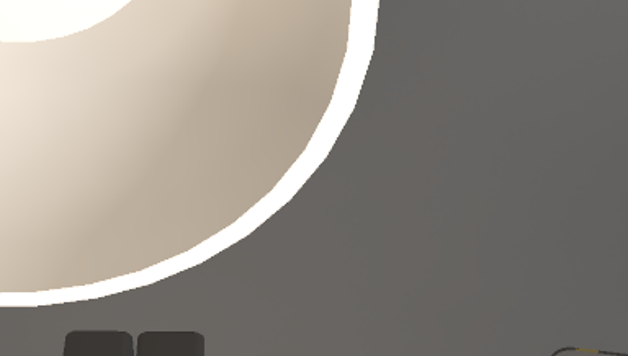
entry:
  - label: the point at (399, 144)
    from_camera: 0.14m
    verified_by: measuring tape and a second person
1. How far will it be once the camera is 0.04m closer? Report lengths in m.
0.1m
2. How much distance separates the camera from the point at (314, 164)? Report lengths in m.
0.099m
